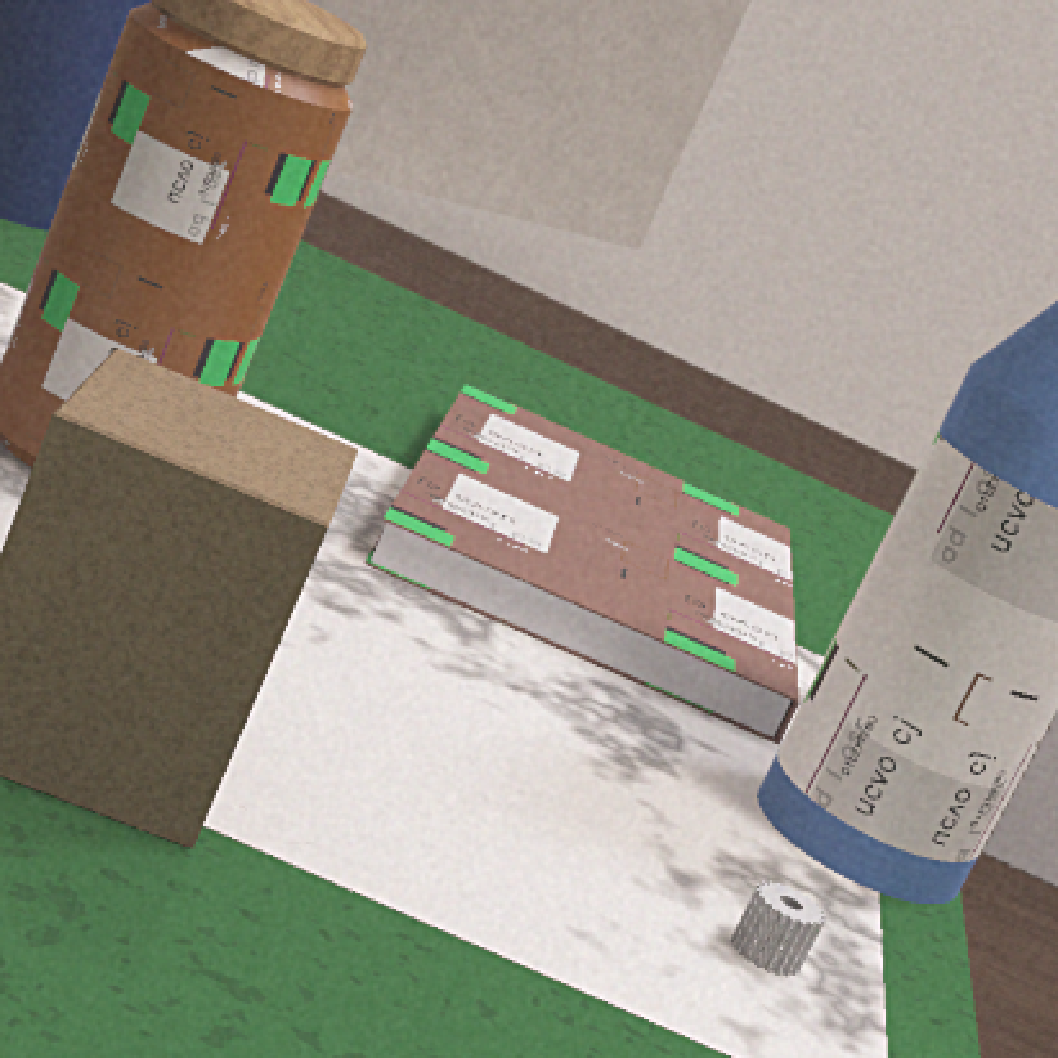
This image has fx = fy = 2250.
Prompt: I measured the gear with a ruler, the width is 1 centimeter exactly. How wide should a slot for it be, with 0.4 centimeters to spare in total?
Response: 1.4 centimeters.

